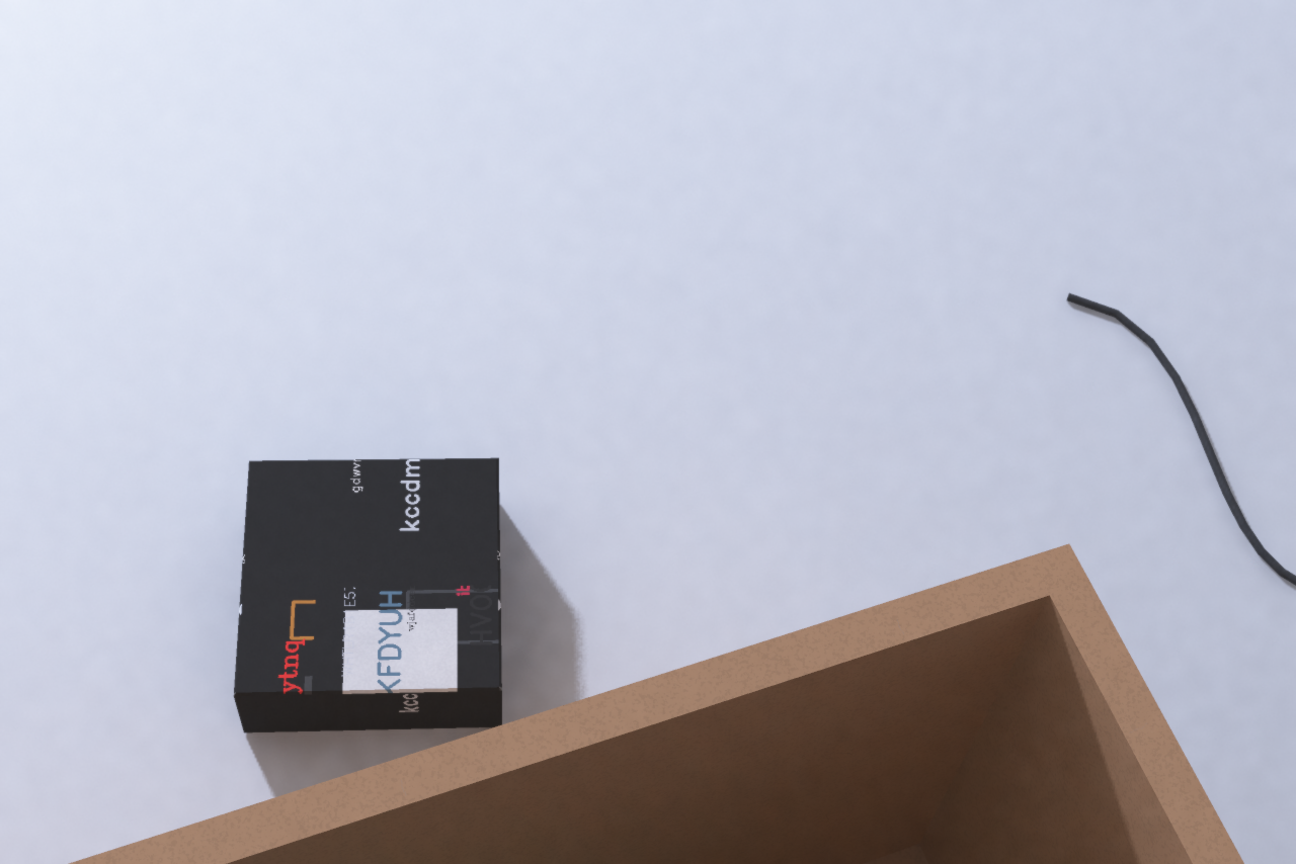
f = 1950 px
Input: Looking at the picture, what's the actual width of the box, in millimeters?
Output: 80 mm
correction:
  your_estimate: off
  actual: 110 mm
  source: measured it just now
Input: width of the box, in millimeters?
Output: 110 mm
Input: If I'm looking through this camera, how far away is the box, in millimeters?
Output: 829 mm
